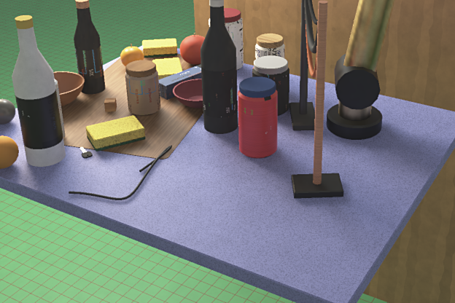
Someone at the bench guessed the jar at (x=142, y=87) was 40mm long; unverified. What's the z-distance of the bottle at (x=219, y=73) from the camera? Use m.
1.43
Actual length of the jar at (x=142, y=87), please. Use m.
0.12
